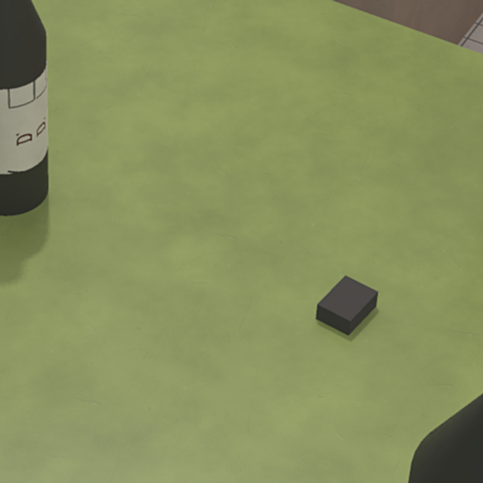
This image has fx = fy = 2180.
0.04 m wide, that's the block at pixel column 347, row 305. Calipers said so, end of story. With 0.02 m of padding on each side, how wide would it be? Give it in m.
That would be 0.08 m.

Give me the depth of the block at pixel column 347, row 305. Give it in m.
The camera is 1.52 m from the block at pixel column 347, row 305.

